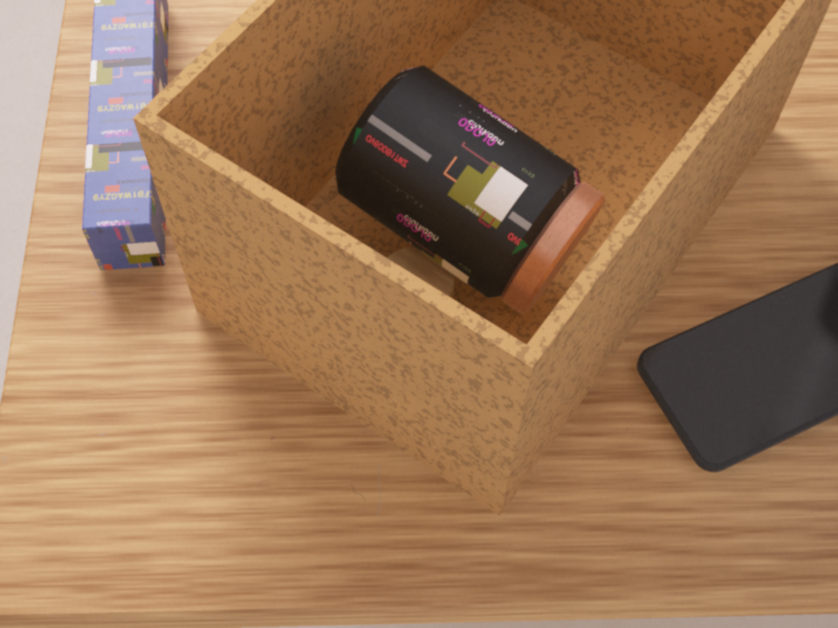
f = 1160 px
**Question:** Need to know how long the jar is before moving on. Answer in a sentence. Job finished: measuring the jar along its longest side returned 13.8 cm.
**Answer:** The answer is 13.8 cm.

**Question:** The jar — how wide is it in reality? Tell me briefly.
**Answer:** 8.7 cm wide.

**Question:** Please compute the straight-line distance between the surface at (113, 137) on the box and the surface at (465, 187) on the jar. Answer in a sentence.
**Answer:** It comes to 24.1 cm.

